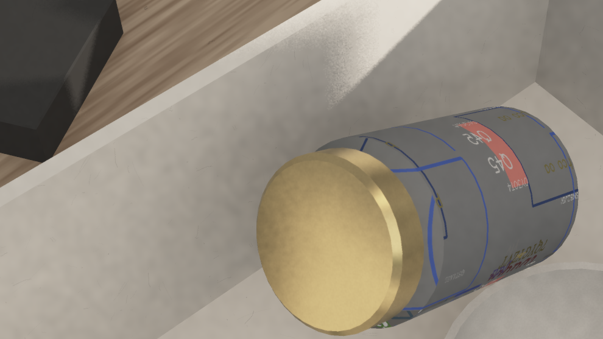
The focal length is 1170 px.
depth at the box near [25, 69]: 0.51 meters
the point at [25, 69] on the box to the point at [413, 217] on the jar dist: 0.23 meters
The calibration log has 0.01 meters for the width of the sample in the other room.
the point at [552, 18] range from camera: 0.48 meters
